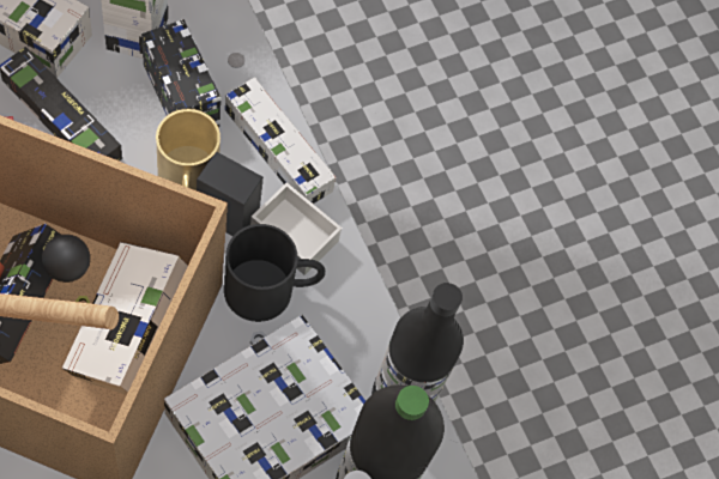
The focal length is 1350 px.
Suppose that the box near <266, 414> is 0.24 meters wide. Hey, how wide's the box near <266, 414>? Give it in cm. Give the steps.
Actual size ≈ 24.0 cm (your figure)
Answer: 24.0 cm
